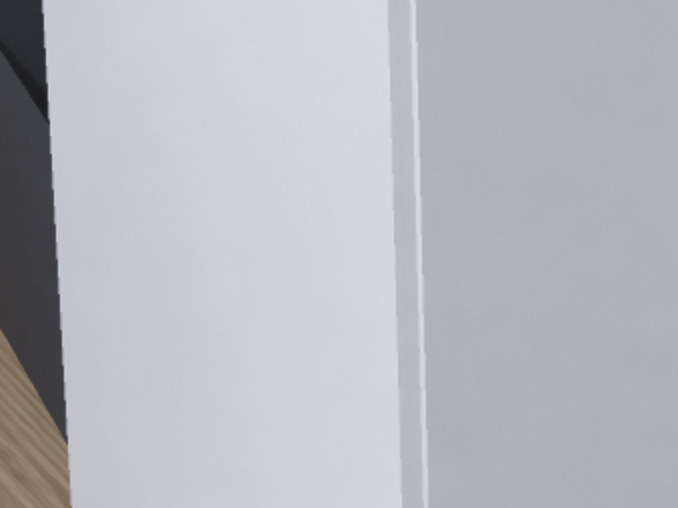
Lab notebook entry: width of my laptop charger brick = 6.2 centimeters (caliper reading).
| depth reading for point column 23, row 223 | 152 centimeters |
